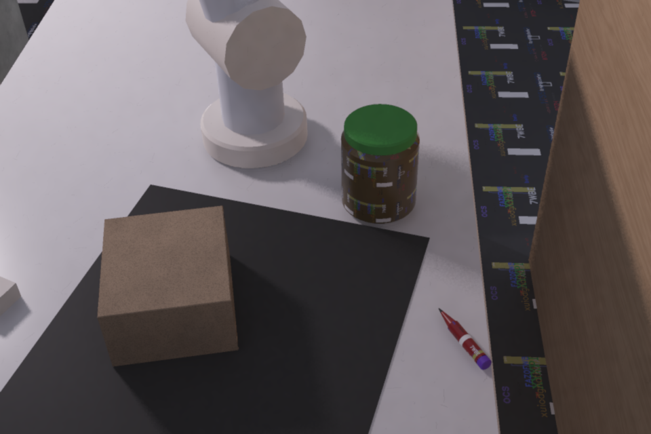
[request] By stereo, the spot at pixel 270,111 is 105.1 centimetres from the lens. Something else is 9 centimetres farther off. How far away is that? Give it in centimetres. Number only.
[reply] 114.1
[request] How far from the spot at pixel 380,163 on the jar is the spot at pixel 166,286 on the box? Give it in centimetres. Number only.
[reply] 27.1
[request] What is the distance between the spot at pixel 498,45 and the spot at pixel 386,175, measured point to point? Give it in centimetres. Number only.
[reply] 186.2
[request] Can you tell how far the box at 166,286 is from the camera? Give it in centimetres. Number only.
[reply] 81.1
